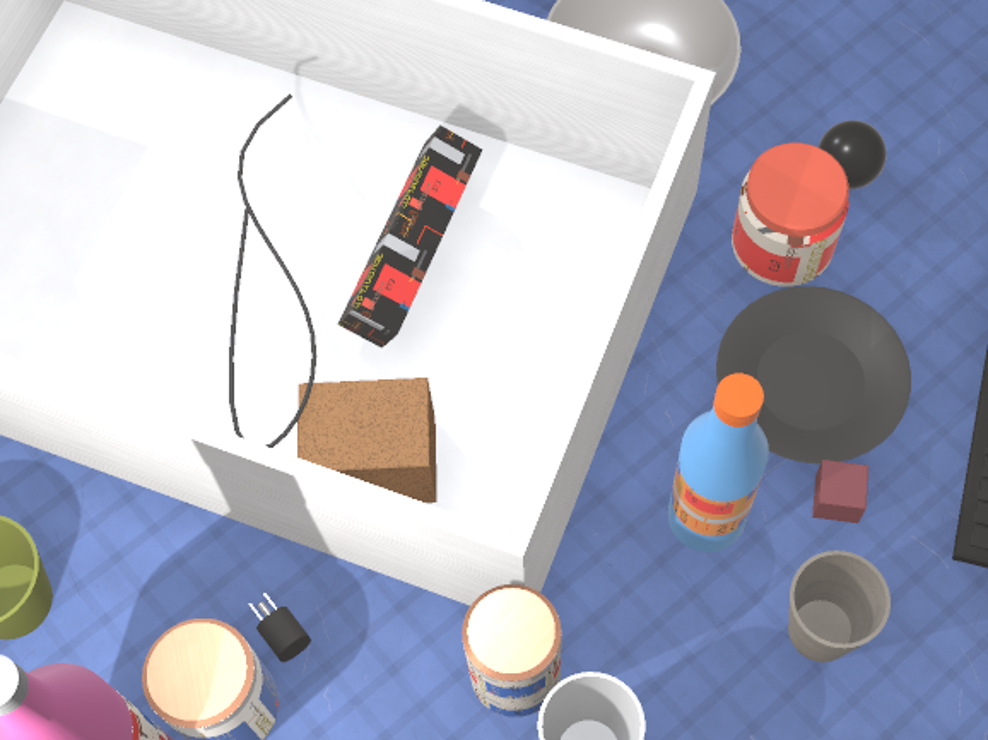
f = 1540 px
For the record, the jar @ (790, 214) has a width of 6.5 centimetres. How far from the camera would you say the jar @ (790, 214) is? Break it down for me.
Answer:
Physical size: about 6.5 cm (your figure)
Edge pixels: (741, 198), (840, 231)
Apparent size = sqrt((840 - 741)^2 + (231 - 198)^2) = 104 px
Depth = focal length * physical size / apparent size = 1540 * 6.5 / 104 = 96.2 cm
